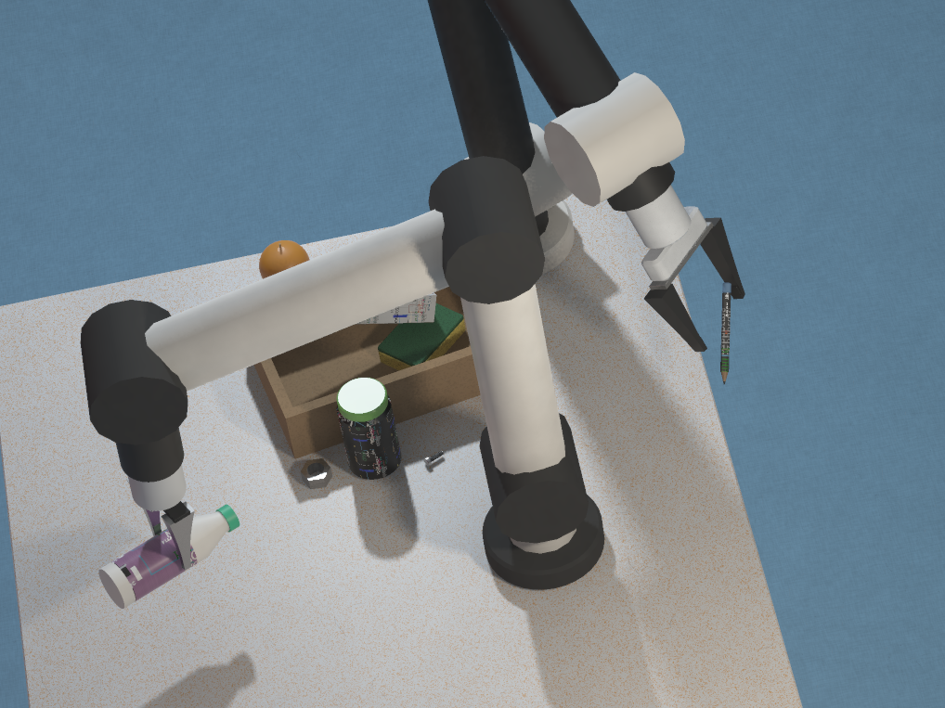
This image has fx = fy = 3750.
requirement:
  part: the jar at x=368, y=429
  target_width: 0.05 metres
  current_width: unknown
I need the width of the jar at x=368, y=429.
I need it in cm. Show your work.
Distance from the camera ≈ 443.6 cm
Edges: (342, 433), (395, 423)
Span in pixels = sqrt((395 - 342)^2 + (433 - 423)^2) = 54 px
True span = distance from the camera * span in pixels / focal length = 443.6 * 54 / 3750 = 6.4 cm
